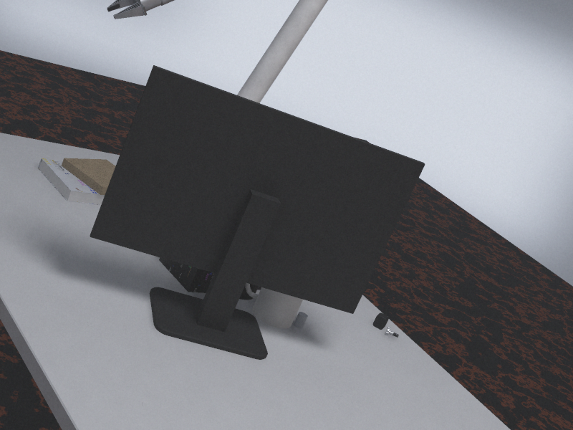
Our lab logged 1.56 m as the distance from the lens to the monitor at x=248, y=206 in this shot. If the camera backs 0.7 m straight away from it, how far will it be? 2.26 m
